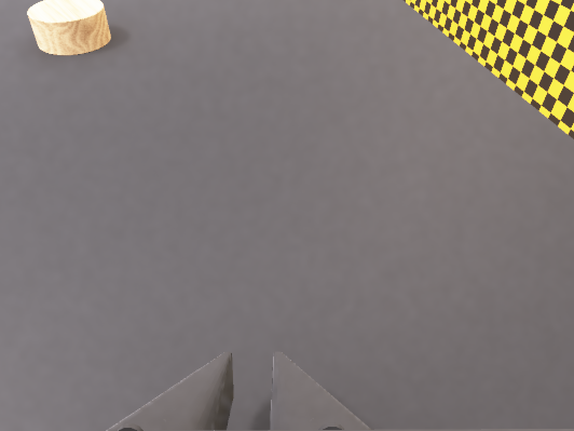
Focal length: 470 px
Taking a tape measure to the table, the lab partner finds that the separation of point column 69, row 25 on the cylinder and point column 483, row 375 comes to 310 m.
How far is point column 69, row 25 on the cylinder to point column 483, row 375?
310 m can't be right. It looks like about 313 millimeters.

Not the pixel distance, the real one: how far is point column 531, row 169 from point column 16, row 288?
238 millimeters

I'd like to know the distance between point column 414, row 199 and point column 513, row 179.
53 millimeters

